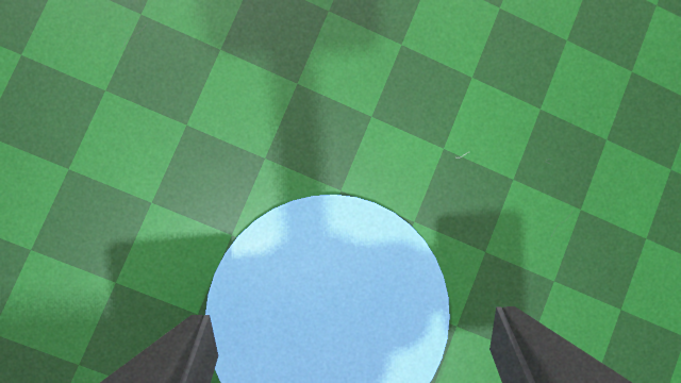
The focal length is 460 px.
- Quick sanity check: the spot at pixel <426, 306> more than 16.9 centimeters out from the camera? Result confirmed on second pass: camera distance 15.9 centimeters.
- No.
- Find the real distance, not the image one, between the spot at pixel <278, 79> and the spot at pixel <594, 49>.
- About 11.8 centimeters.
